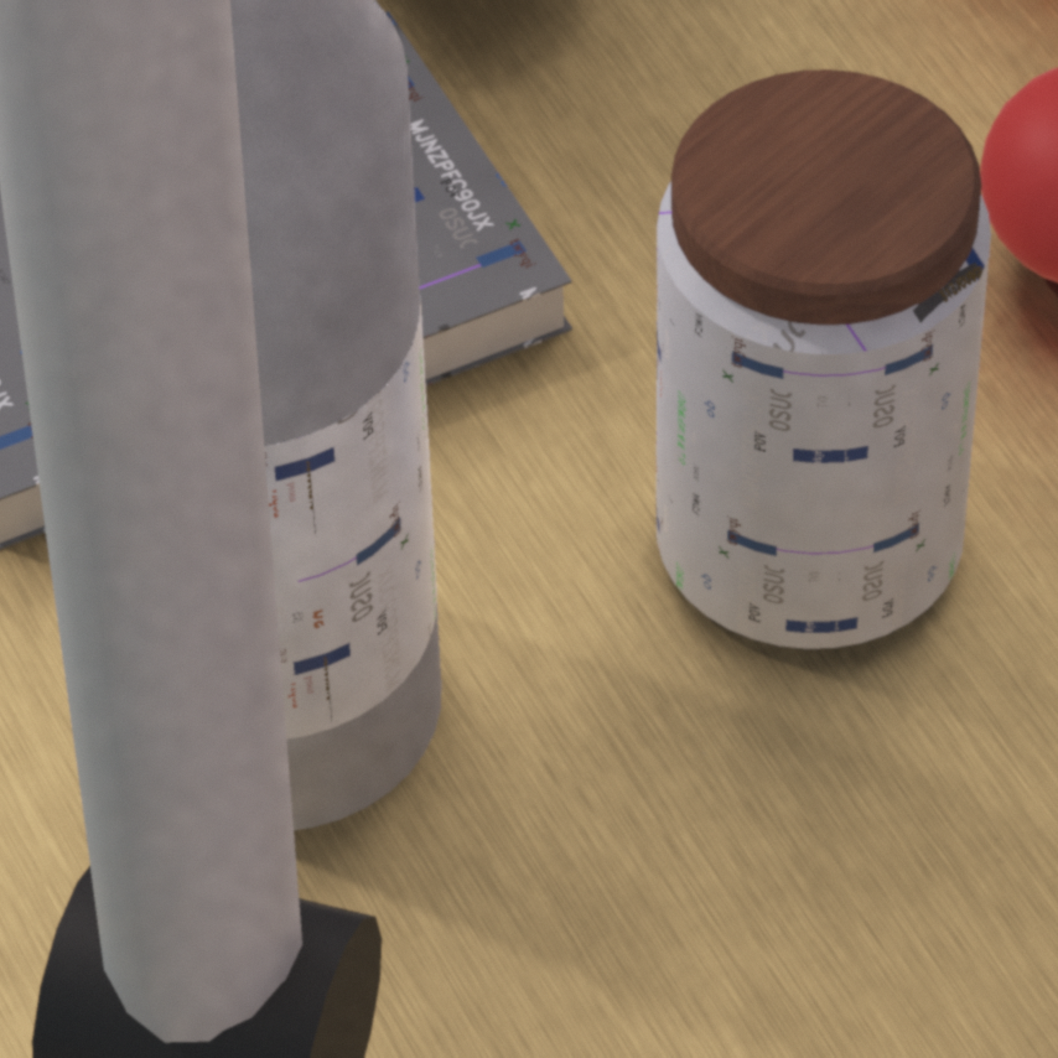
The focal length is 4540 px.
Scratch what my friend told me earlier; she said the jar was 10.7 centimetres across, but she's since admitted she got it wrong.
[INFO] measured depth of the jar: 111.9 centimetres
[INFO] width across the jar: 8.2 centimetres
